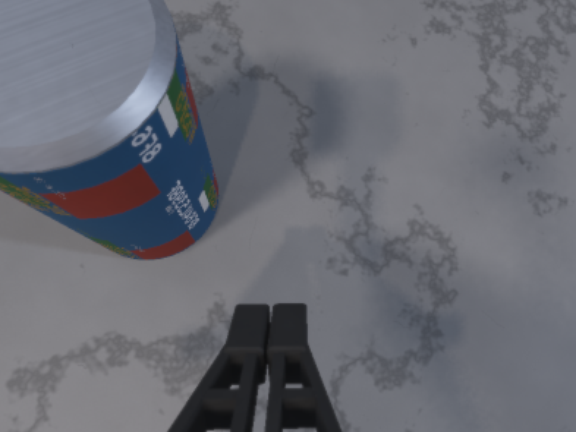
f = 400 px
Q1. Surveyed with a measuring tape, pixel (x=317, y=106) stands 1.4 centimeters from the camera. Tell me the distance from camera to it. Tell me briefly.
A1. About 23.7 centimeters, going by the photo. Is 1.4 centimeters a typo?

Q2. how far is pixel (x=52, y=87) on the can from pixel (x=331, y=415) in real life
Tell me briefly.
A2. My estimate is 9.2 centimeters.

